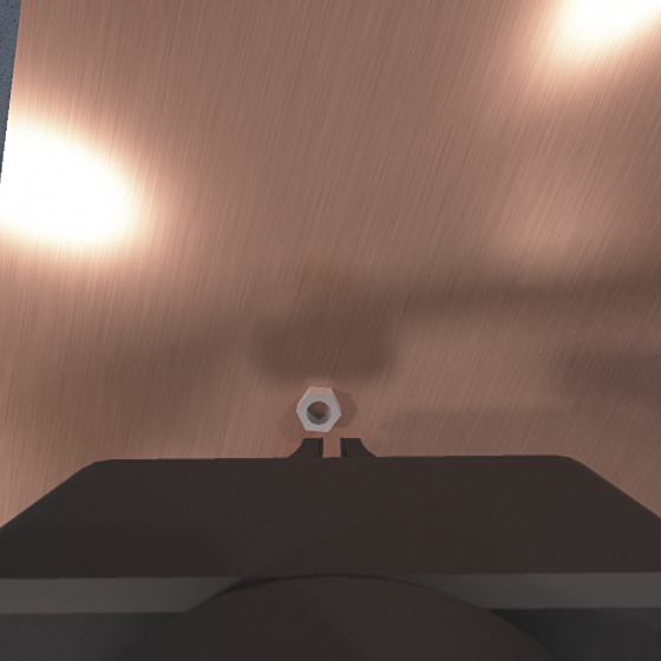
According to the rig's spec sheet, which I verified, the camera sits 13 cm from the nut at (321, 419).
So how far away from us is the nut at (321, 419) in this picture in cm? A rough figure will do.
13 cm
